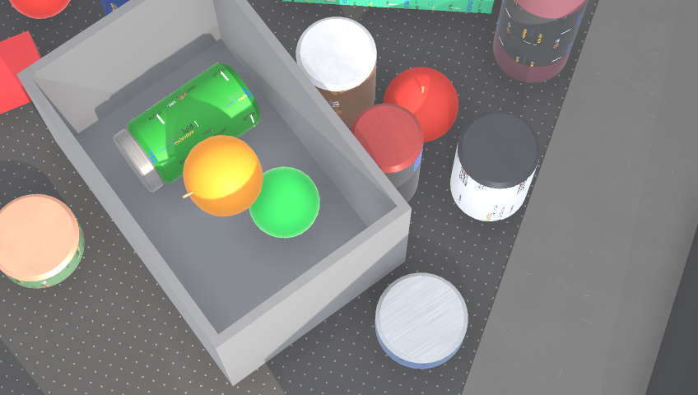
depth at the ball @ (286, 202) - 51.3 inches
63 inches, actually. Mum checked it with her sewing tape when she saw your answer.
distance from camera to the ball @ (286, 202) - 63 inches
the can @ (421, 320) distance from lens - 63 inches
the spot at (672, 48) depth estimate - 104.3 inches
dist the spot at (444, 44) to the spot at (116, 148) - 16.5 inches
